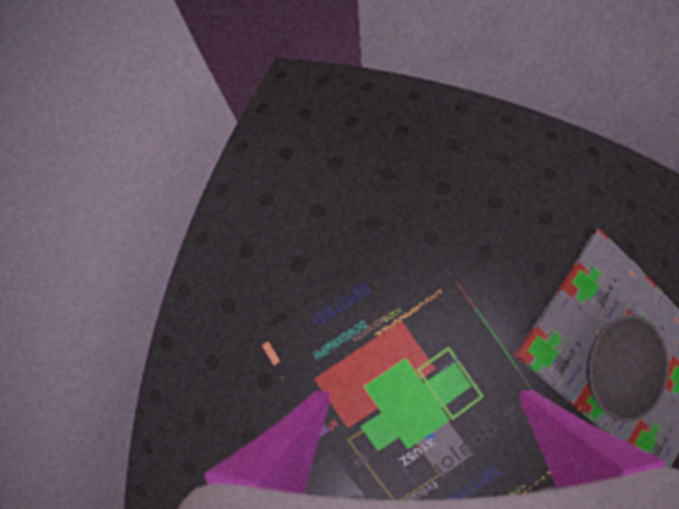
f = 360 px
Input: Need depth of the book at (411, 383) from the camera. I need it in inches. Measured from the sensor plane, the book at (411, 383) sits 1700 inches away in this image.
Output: Roughly 9 inches. The 1700 inches figure must have the wrong number or unit.
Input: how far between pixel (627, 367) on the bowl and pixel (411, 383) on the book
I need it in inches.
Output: about 7 inches
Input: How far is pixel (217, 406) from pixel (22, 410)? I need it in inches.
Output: about 8 inches
